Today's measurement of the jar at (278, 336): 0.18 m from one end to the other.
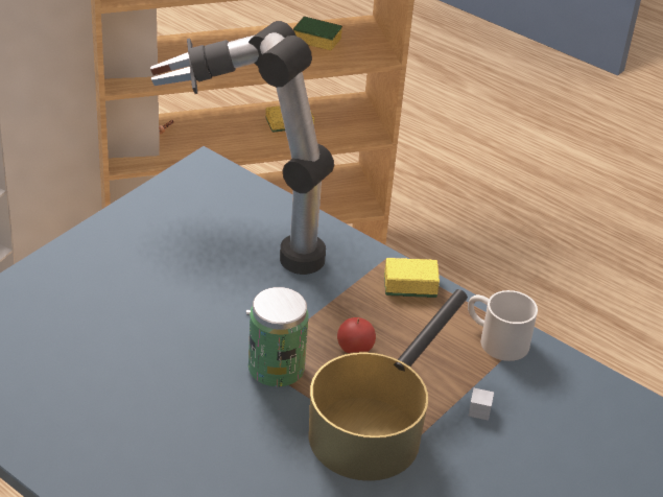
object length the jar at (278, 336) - 0.18 m
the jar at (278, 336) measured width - 0.1 m
